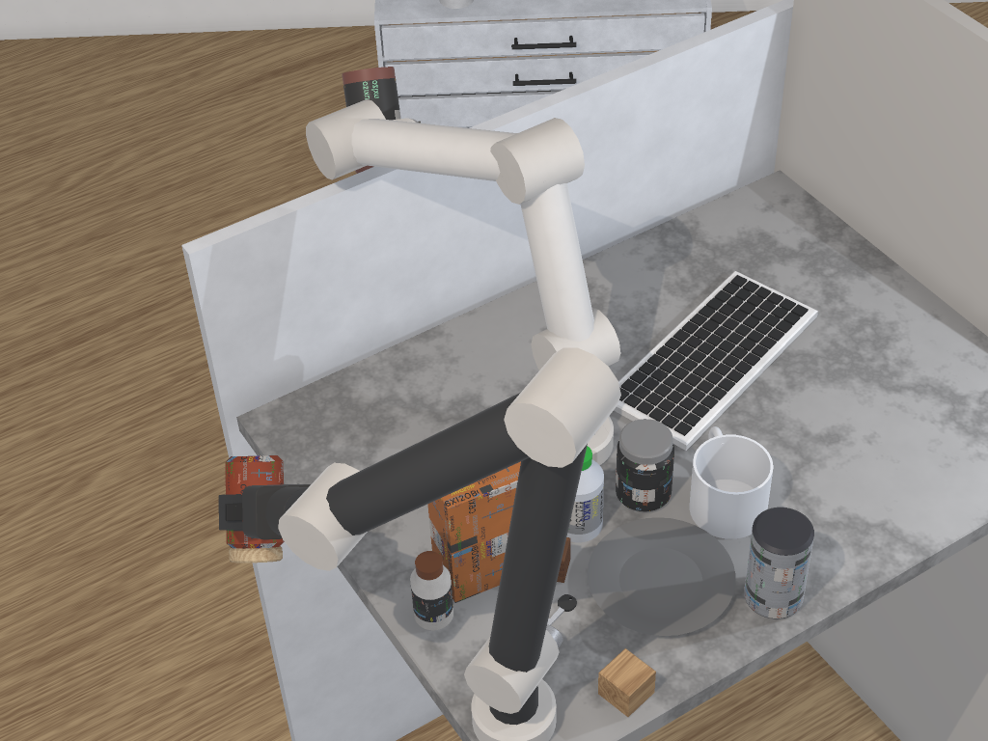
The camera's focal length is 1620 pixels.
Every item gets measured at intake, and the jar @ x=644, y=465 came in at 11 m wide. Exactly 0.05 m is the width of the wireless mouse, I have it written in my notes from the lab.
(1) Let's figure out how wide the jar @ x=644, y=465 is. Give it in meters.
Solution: About 0.06 m, going by the photo. Is 11 m a typo?
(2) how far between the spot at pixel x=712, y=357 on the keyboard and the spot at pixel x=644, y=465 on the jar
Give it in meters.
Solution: About 0.27 m apart.
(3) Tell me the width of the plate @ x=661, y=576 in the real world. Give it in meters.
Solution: Around 0.17 m across.
